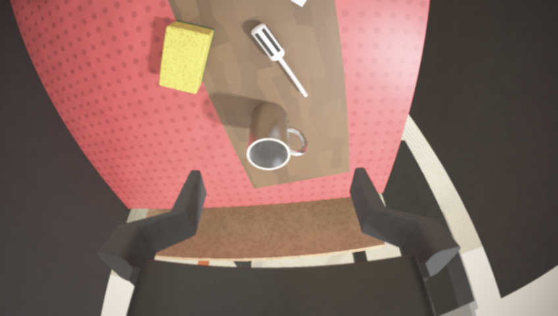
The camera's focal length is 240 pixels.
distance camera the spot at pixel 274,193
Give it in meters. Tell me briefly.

I'd estimate 0.598 metres.

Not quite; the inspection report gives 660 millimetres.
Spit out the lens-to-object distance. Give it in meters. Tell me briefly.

Depth: 0.66 metres.

